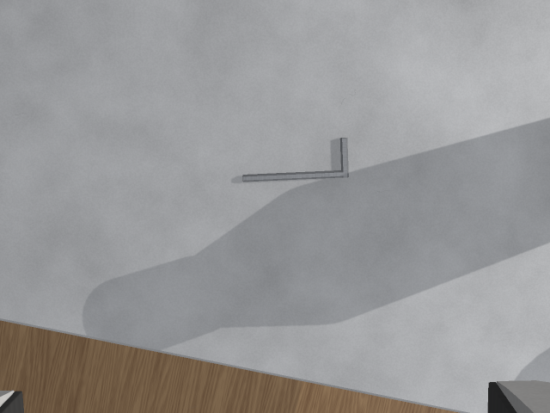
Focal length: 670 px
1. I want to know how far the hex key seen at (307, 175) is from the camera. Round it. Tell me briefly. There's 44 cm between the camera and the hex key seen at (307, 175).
According to the information above, 44 cm.
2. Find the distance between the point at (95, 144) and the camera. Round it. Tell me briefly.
45 cm from the camera.
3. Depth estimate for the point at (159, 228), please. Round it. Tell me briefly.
Depth: 45 cm.
